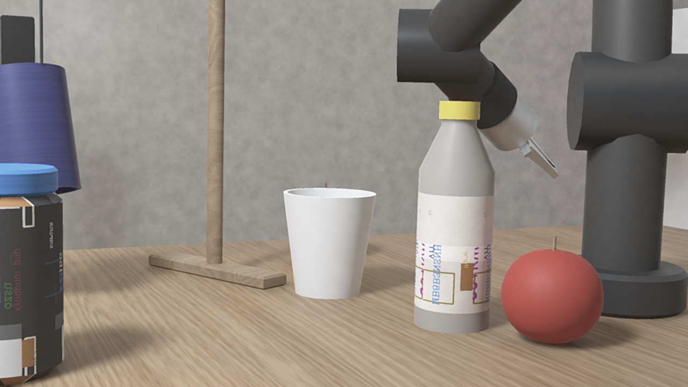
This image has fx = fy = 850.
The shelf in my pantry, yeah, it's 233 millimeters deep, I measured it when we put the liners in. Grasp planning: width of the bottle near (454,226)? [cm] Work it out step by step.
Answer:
Distance ≈ 63.0 cm
Opposite edges: (417, 215), (493, 218)
Size in pixels = √((493 − 417)² + (218 − 215)²) = 76 px
Physical size = distance × size in pixels / focal length = 63.0 × 76 / 850 = 5.6 cm
